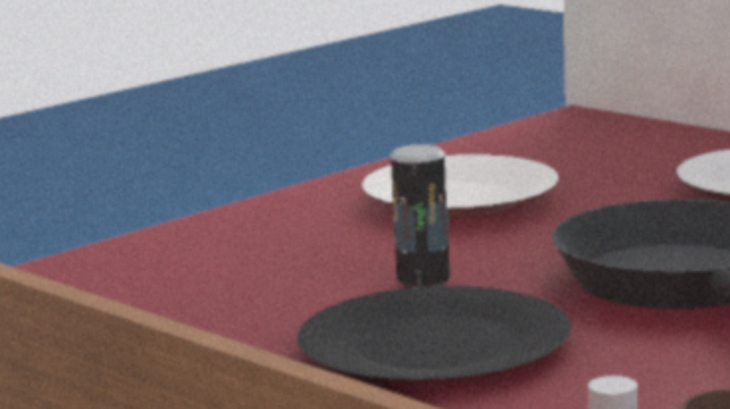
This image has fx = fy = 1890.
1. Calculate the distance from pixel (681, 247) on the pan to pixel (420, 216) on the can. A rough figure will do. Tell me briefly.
That's roughly 1 foot.
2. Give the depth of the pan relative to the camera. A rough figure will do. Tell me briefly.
6 feet from the camera.
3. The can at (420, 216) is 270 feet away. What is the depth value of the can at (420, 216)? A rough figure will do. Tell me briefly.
Roughly 6 feet. The 270 feet figure must have the wrong number or unit.
